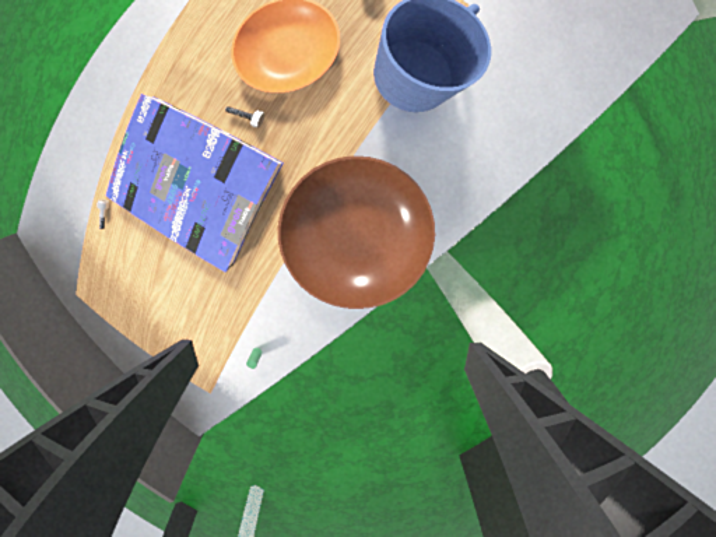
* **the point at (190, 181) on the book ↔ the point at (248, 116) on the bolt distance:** 98 millimeters
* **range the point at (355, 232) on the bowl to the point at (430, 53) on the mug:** 230 millimeters
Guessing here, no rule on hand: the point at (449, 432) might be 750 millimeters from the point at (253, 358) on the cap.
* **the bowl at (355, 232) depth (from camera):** 351 millimeters
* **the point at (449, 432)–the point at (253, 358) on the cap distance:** 1489 millimeters
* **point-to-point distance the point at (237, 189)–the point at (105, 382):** 451 millimeters
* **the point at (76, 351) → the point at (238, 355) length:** 342 millimeters
